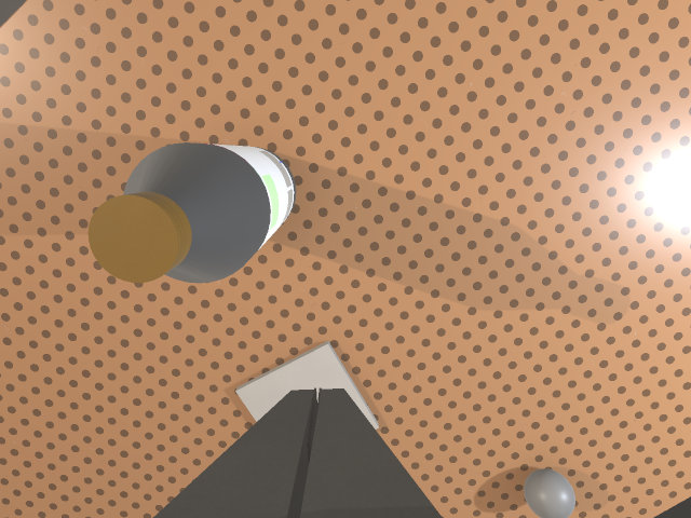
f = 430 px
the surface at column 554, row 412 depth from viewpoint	14.7 inches.
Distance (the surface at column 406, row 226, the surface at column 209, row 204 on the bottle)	7.6 inches.
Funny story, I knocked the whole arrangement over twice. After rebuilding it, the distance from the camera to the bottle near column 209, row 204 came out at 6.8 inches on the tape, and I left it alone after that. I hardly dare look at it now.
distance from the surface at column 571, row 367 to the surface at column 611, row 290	2.8 inches.
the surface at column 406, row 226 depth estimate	13.2 inches.
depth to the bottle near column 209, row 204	6.8 inches.
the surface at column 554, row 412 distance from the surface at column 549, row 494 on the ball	2.6 inches.
